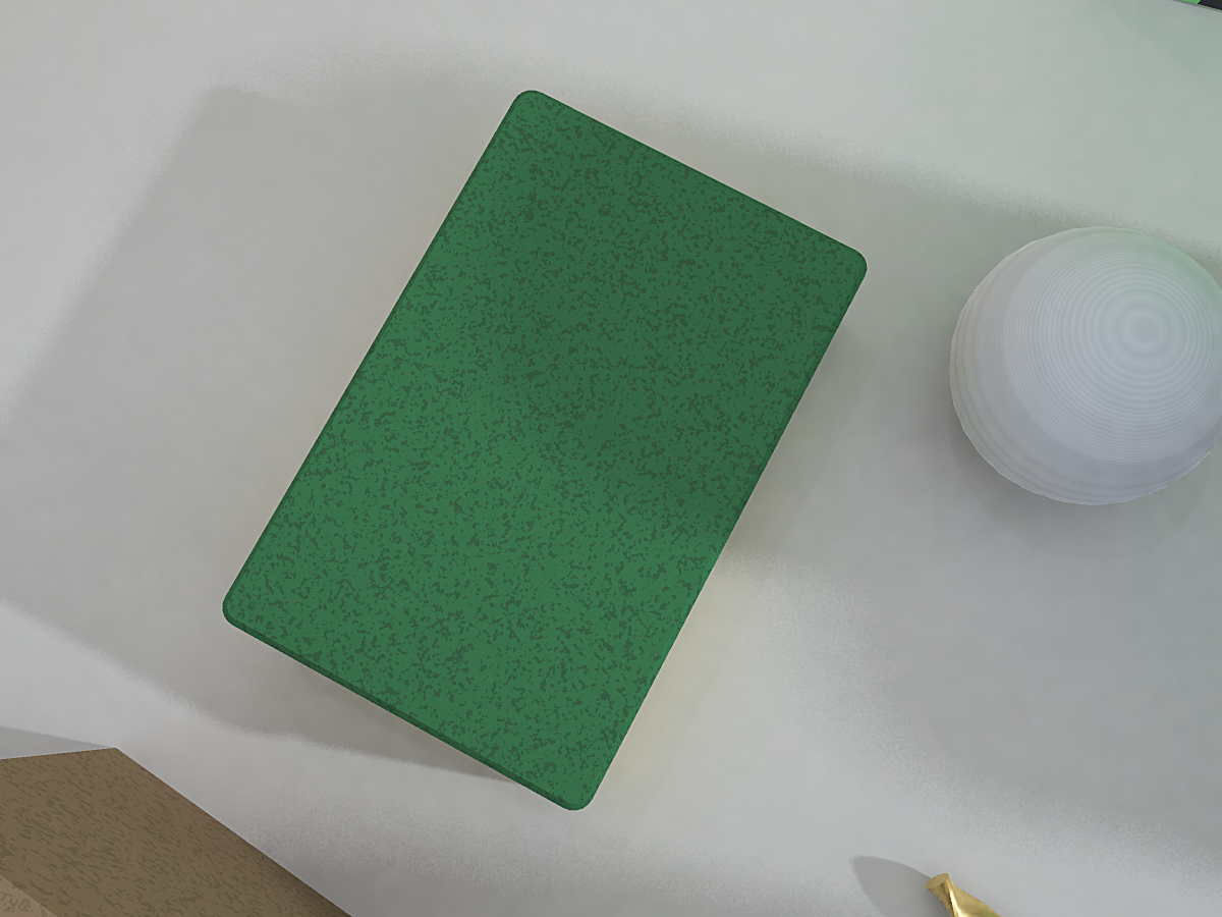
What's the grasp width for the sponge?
around 6 cm

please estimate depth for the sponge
around 19.7 cm

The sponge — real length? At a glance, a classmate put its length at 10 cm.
around 9.2 cm

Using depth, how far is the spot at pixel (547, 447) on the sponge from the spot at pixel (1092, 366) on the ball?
around 7.8 cm

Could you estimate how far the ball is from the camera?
around 18.8 cm

